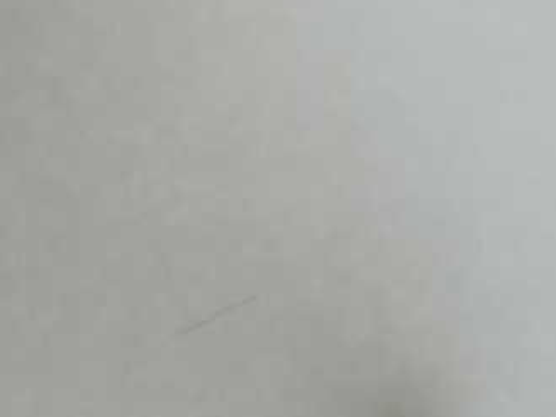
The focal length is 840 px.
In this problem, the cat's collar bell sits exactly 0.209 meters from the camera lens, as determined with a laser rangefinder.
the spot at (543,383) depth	0.159 meters
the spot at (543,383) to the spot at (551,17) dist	0.066 meters
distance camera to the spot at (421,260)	0.152 meters
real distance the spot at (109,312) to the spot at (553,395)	0.083 meters
